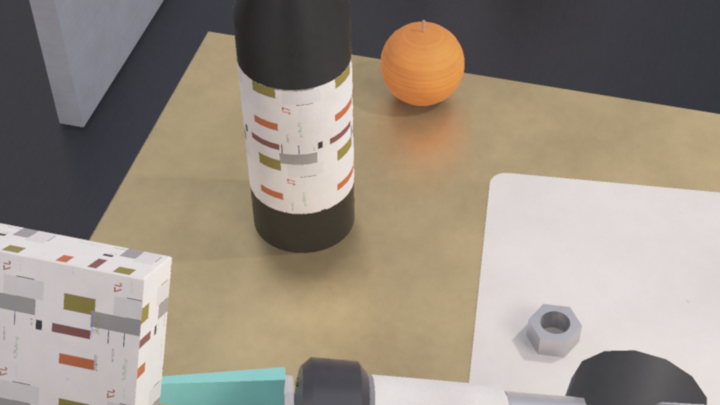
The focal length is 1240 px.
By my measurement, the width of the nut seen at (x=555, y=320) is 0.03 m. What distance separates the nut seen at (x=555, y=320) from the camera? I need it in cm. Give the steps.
True span = 3.0 cm (as stated)
Edges: (528, 327), (580, 333)
Span in pixels = sqrt((580 - 528)**2 + (333 - 327)**2) = 52 px
Distance from the camera = focal length * true span / span in pixels = 1240 * 3.0 / 52 = 71.5 cm
